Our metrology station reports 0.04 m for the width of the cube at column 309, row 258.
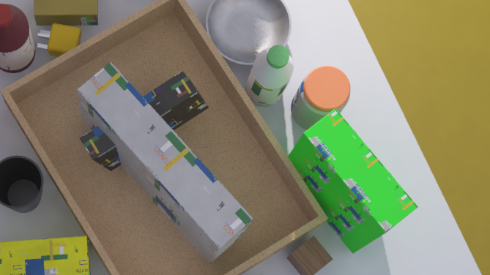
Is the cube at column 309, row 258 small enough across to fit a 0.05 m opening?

yes

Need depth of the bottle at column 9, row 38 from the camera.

roughly 1.25 m

